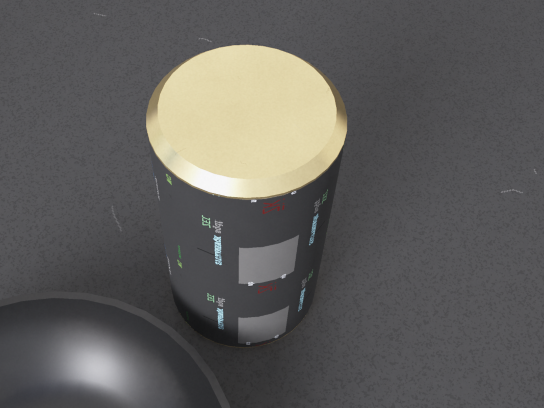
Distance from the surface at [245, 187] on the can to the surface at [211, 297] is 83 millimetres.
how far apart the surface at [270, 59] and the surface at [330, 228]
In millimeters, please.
142 millimetres
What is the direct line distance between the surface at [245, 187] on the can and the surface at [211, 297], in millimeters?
83 millimetres
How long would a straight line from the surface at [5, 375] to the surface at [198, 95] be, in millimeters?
163 millimetres
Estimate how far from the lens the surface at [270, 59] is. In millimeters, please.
271 millimetres
